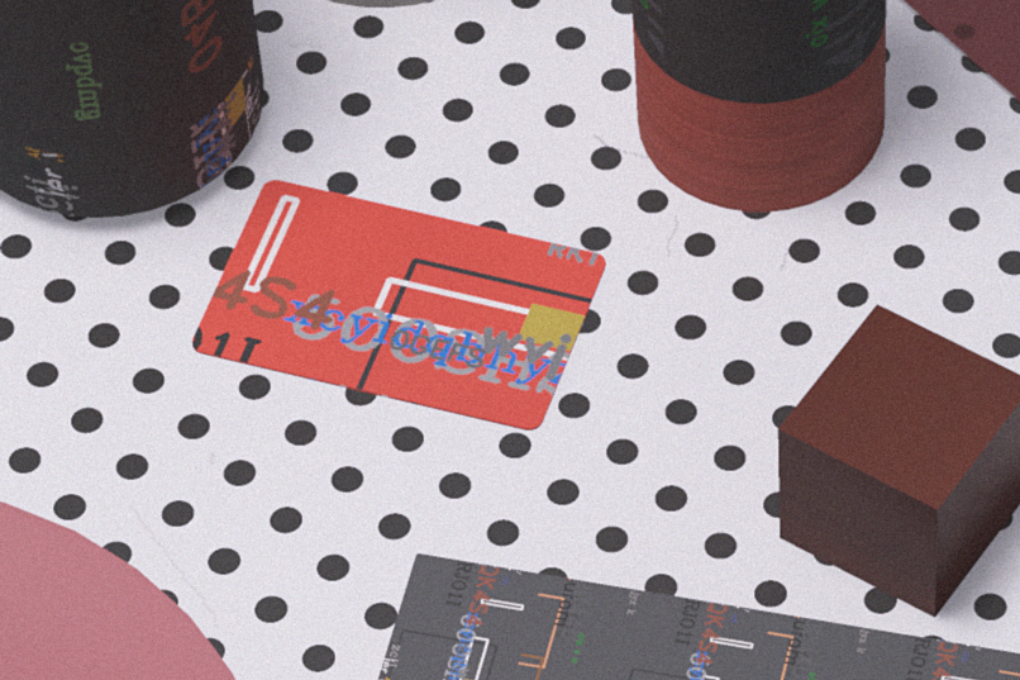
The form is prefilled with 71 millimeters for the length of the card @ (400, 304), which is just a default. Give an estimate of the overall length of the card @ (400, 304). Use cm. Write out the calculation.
Distance: about 121.5 cm
Edges: (228, 263), (573, 344)
Apparent size = sqrt((573 - 228)^2 + (344 - 263)^2) = 354 px
Focal length: about 5170 px
True size = distance * apparent size / focal length = 121.5 * 354 / 5170 = 8.3 cm
